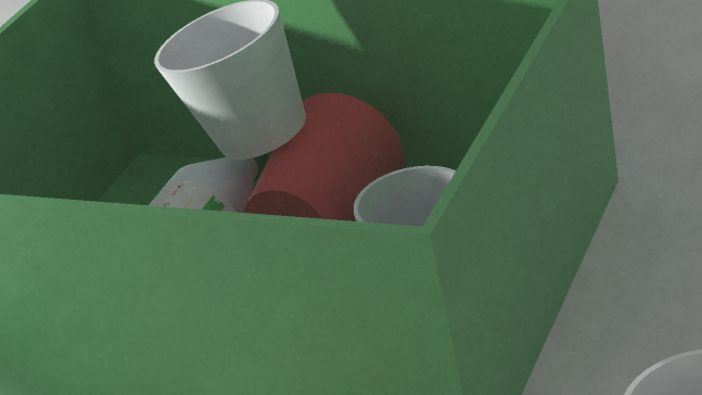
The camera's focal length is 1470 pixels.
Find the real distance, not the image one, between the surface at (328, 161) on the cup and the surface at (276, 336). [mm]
About 198 millimeters, straight-line.
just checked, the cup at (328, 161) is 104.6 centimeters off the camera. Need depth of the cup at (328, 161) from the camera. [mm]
According to the information above, 1046 millimeters.
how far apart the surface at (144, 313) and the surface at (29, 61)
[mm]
It comes to 317 millimeters.
